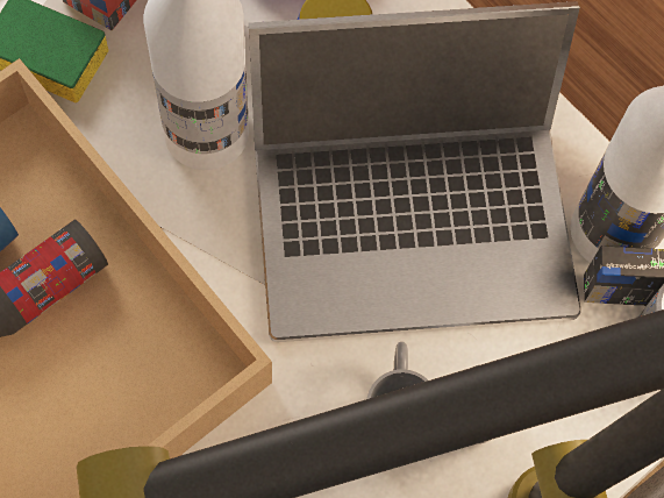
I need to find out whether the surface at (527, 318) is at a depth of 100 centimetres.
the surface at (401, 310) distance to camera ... 134.5 centimetres.
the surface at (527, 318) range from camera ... 134.7 centimetres.
